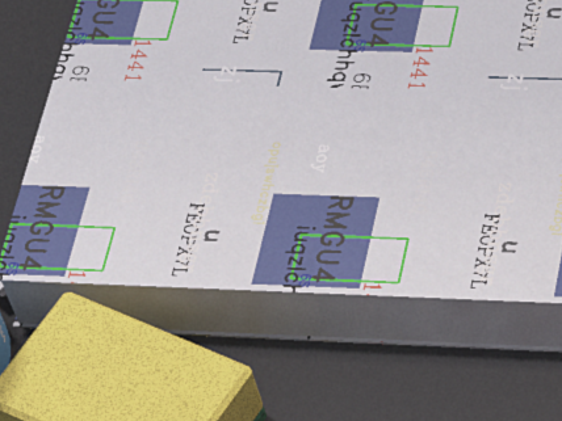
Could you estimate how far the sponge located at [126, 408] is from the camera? 128 cm
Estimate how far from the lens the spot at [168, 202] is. 134 cm
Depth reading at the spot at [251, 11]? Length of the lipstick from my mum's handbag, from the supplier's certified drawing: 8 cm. 139 cm
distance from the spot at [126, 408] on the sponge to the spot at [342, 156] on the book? 14 cm
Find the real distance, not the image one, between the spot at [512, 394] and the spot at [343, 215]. 10 cm
